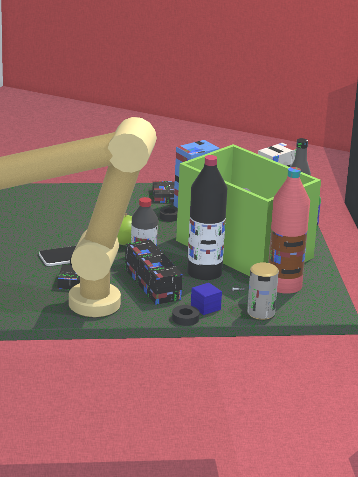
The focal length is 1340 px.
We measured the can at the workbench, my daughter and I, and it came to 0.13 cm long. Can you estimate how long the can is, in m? 0.13 cm can't be right. It looks like about 0.13 meters.
